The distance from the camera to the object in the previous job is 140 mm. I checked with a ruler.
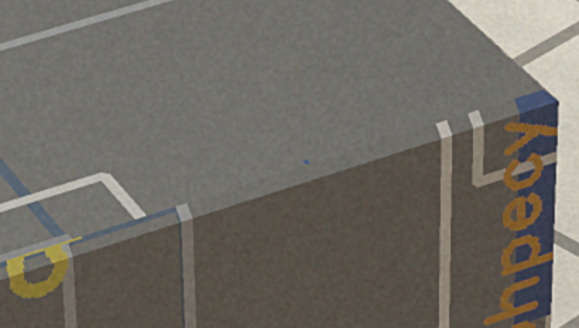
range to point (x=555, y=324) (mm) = 522
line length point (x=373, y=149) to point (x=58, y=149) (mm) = 22
